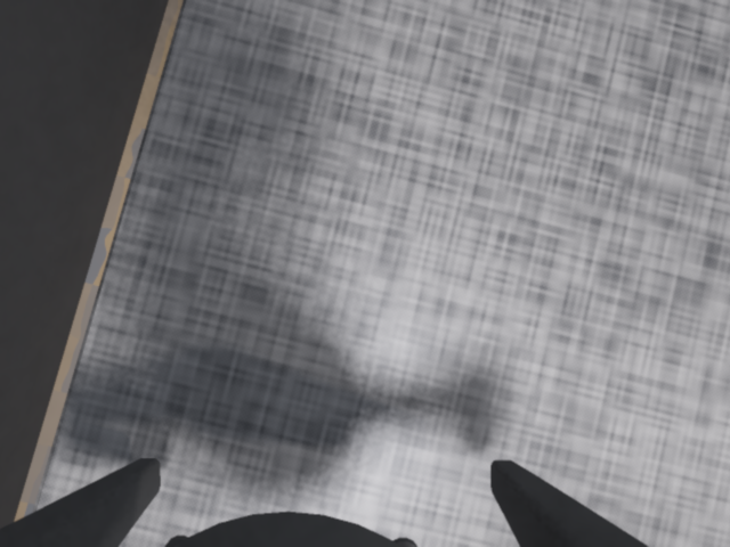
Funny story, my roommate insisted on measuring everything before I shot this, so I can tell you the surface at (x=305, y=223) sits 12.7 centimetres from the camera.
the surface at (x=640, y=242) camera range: 13.7 centimetres
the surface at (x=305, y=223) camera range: 12.7 centimetres
